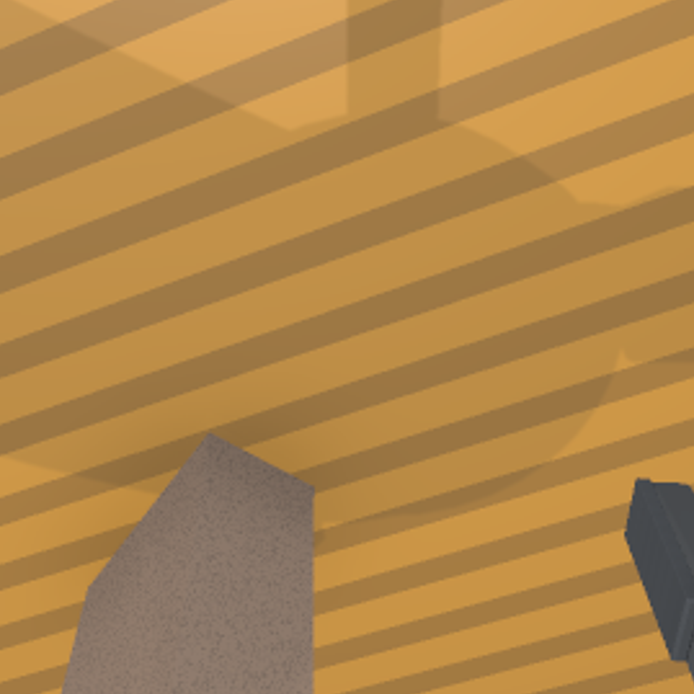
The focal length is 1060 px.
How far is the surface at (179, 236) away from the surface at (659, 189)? 12.3 cm
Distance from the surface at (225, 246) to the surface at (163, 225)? 1.7 cm
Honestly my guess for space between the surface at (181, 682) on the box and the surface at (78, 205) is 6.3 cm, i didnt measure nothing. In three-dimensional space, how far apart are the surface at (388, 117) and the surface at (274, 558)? 11.9 cm
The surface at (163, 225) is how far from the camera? 27.2 cm
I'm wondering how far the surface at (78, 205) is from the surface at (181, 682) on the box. 11.9 cm
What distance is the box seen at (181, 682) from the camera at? 23.5 cm
